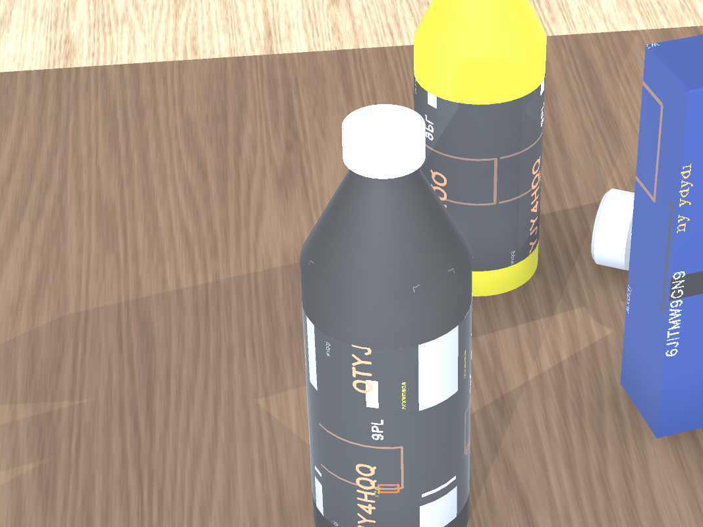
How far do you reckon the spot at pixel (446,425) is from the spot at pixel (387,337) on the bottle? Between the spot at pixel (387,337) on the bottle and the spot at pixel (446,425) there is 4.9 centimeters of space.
4.9 centimeters.
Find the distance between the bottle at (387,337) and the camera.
59.5 centimeters.
